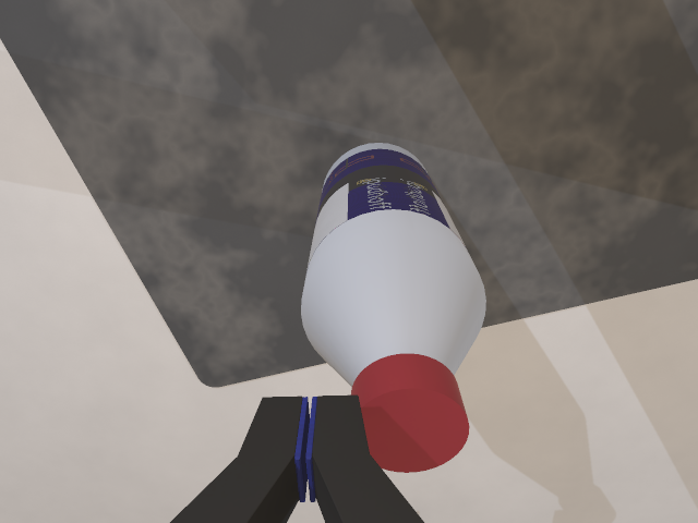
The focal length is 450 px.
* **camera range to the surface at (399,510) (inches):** 3
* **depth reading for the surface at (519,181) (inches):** 10.5
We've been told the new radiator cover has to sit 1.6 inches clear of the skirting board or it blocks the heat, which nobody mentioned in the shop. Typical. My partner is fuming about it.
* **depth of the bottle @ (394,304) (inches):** 5.2
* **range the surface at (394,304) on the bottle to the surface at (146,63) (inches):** 7.8
